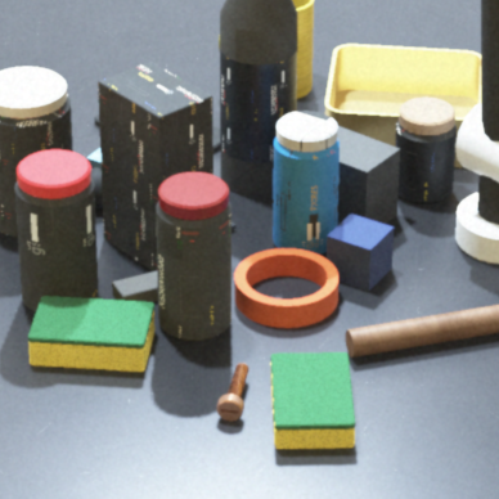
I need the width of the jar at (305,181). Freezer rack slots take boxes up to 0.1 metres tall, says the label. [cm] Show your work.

Distance: about 197.7 cm
Opposite edges: (274, 182), (337, 183)
Apparent size = sqrt((337 - 274)^2 + (183 - 182)^2) = 63 px
Focal length: about 2100 px
Real size = distance * apparent size / focal length = 197.7 * 63 / 2100 = 5.9 cm
